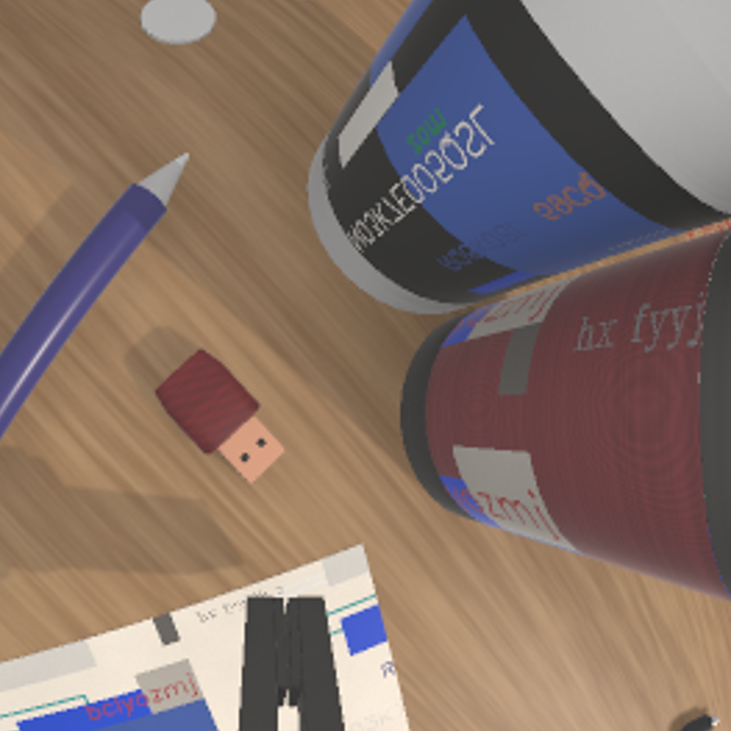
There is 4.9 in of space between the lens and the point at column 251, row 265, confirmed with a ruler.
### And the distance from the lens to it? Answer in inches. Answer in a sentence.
The point at column 251, row 265 has a depth from the camera of 4.9 in.

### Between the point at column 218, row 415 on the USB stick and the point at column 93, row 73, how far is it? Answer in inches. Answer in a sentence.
In the real scene, the point at column 218, row 415 on the USB stick and the point at column 93, row 73 are separated by 3.9 in, point to point.

